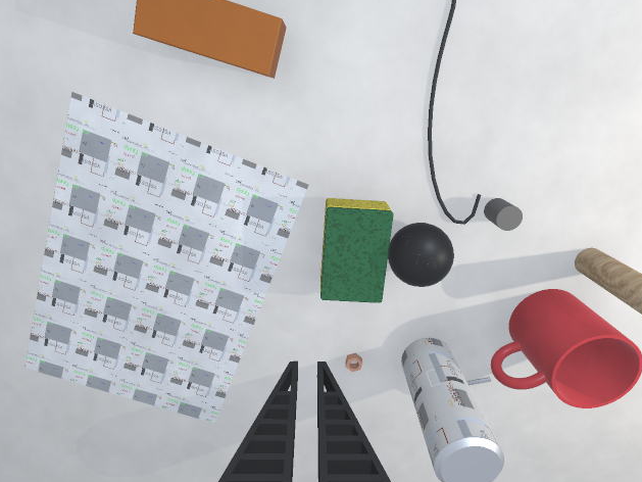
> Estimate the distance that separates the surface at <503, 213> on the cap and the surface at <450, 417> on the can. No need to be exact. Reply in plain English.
The segment joining the surface at <503, 213> on the cap and the surface at <450, 417> on the can has a length of 17 centimetres.
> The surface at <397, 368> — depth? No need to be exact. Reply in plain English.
The range from the camera to the surface at <397, 368> is 42 centimetres.
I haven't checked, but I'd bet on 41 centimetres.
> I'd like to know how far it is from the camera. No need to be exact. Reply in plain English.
The camera is separated from the surface at <397, 368> by 42 centimetres.
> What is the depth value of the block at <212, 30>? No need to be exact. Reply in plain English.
Along the camera's viewing axis, the block at <212, 30> is 27 centimetres out.
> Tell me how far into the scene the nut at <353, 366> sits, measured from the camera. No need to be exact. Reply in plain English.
The depth at the nut at <353, 366> is 42 centimetres.
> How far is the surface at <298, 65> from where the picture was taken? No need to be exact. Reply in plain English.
The depth at the surface at <298, 65> is 32 centimetres.
